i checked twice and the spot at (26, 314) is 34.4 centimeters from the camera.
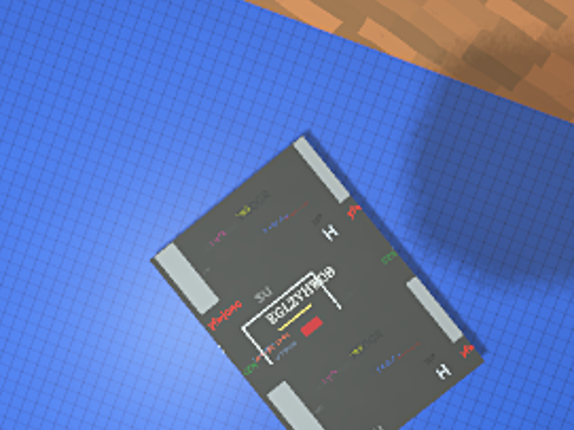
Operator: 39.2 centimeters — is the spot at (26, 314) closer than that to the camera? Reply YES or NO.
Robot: YES
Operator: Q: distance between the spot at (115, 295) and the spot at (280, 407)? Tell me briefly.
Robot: Straight line: 10.6 centimeters.
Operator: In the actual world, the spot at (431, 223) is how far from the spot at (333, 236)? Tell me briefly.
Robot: 5.4 centimeters
